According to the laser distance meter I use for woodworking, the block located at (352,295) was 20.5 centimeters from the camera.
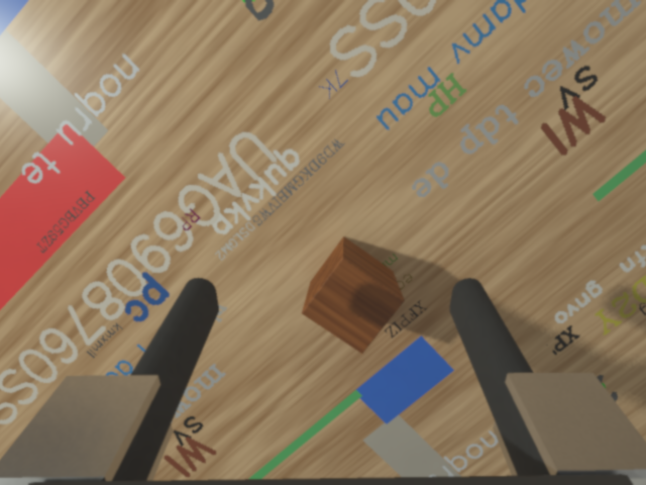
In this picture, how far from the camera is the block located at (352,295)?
20.5 centimeters
